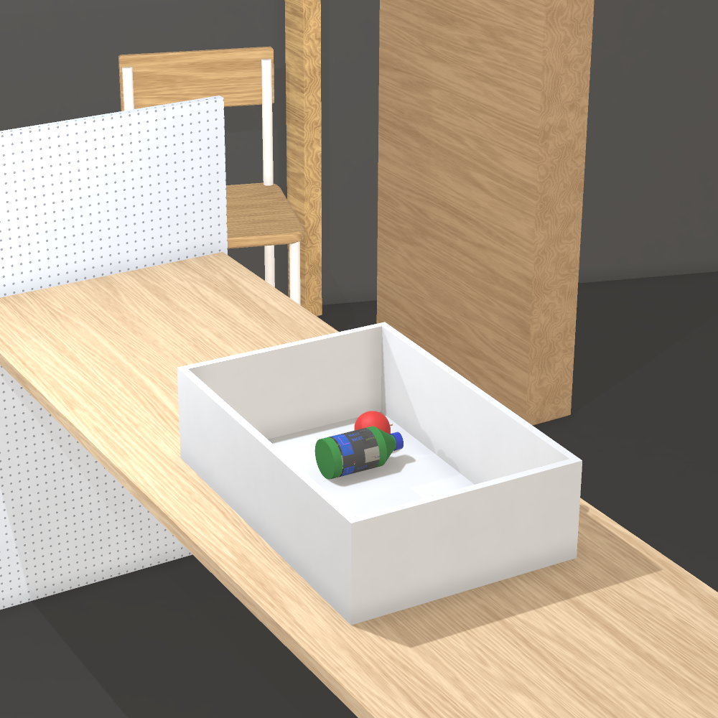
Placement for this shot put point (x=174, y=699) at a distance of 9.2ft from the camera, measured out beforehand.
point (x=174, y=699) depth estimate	9.2ft
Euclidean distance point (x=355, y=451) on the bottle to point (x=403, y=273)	5.4ft
